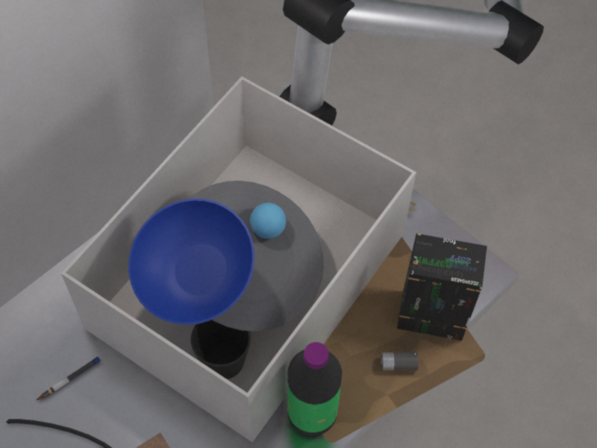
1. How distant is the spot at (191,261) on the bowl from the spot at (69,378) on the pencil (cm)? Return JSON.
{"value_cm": 24.5}
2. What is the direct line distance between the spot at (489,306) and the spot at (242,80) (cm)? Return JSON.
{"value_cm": 49.7}
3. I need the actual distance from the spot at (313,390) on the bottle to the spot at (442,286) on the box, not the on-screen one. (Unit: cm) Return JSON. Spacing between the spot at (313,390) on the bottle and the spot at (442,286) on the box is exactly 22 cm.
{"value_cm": 22}
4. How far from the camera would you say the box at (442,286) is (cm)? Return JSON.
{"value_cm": 125.4}
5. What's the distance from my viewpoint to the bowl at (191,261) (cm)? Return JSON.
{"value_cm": 129.2}
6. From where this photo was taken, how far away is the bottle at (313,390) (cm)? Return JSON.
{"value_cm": 117.9}
